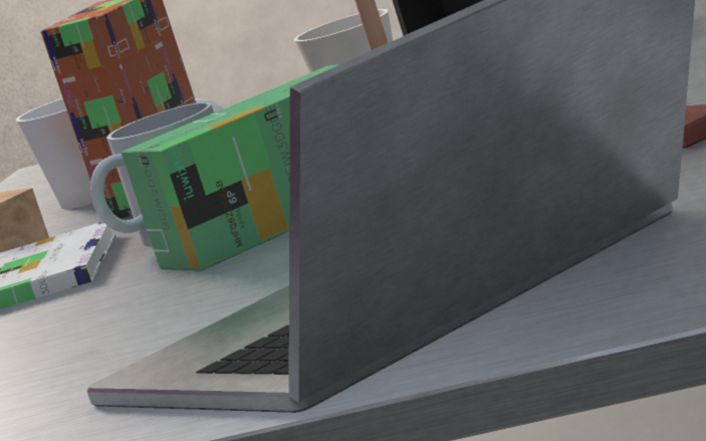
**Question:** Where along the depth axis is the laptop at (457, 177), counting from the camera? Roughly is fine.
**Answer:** 5 feet

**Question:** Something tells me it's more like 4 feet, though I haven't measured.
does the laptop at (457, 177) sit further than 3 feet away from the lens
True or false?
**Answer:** true

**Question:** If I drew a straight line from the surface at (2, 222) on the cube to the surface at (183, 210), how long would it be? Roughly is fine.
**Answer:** 1 foot

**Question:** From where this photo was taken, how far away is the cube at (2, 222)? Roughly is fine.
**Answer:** 7 feet

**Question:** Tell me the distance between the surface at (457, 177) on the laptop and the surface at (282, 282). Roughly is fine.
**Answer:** 1 foot

